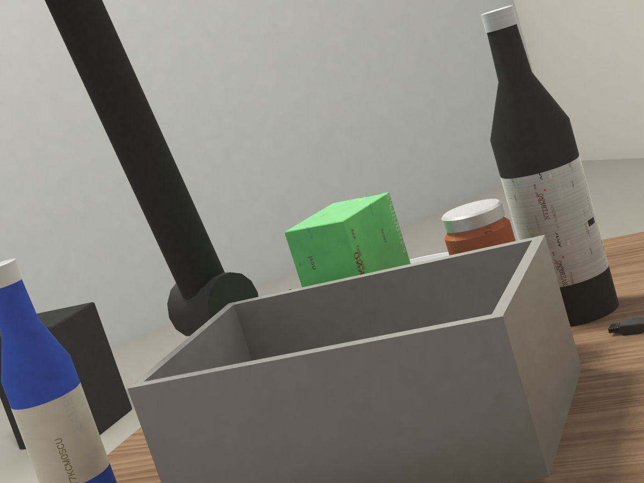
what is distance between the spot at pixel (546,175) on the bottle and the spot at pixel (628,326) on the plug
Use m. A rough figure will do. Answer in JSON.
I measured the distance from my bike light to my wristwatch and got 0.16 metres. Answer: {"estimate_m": 0.16}
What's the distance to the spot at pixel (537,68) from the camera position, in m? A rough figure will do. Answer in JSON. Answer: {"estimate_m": 5.23}
